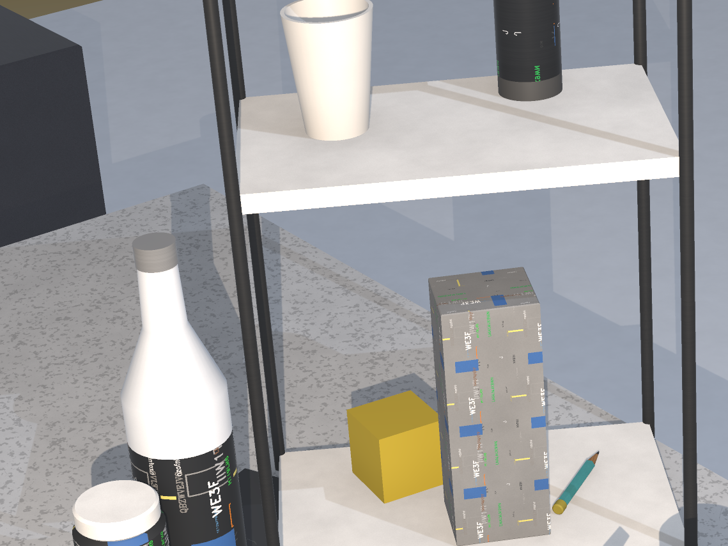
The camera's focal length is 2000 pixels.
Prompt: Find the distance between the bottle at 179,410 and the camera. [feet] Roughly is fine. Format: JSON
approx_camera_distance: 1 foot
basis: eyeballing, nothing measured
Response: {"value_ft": 5}

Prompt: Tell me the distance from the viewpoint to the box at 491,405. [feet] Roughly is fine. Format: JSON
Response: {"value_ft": 5}

